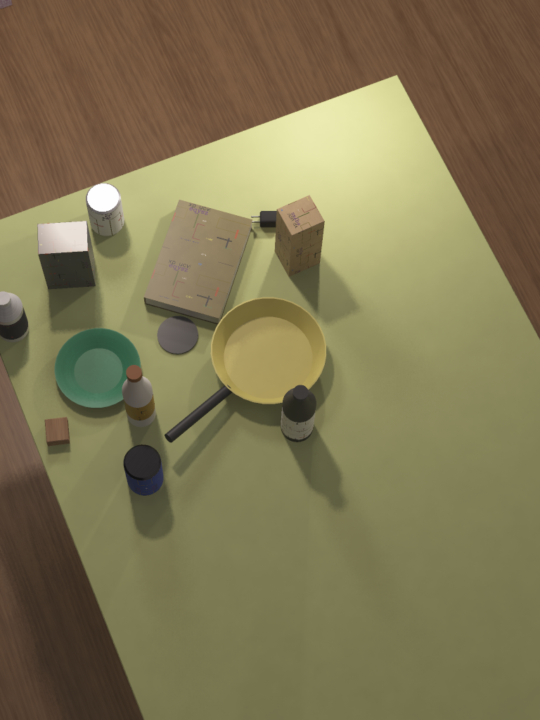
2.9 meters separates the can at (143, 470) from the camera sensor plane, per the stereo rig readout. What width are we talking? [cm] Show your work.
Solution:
Depth = 290.0 cm (your figure)
Endpoints: (125, 473), (161, 467)
Size in pixels = sqrt((161 - 125)**2 + (473 - 467)**2) = 36 px
Focal length ~ 1480 px
True size = depth * size in pixels / focal length = 290.0 * 36 / 1480 = 7.1 cm
